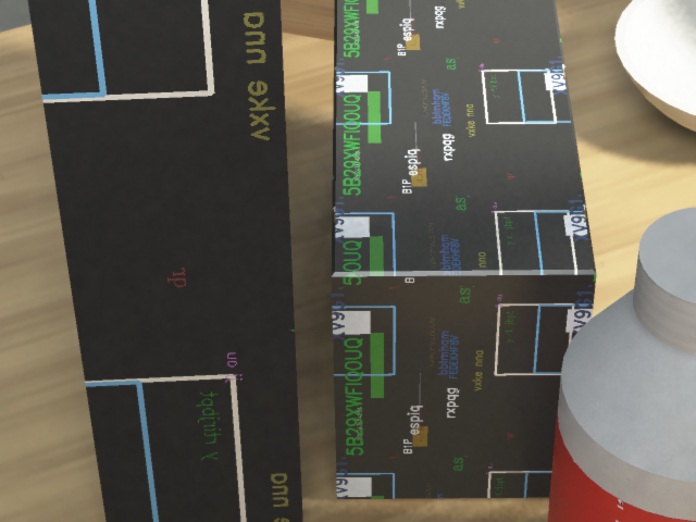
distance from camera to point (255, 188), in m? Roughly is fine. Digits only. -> 0.38
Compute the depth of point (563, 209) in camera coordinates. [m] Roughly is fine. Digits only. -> 0.43
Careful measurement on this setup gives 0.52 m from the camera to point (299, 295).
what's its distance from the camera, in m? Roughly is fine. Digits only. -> 0.52
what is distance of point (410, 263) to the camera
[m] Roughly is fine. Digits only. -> 0.41
